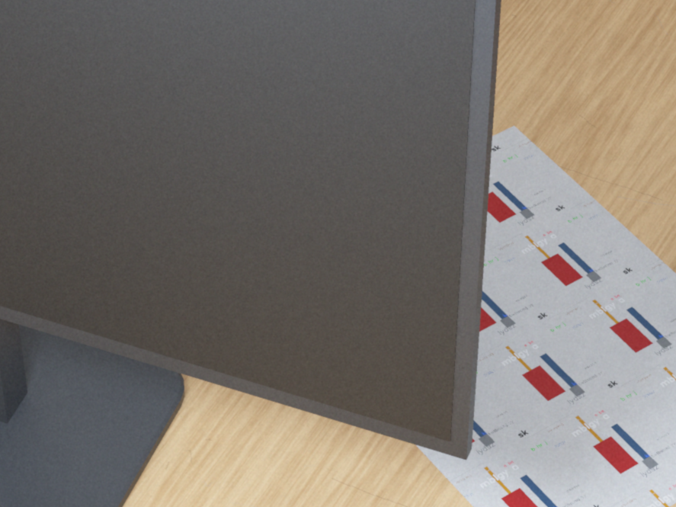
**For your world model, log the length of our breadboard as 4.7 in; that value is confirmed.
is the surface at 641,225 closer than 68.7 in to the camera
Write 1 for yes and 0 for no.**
1

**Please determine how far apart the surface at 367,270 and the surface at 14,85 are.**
Straight line: 7.5 in.

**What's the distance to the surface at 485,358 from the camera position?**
56.6 in or so.

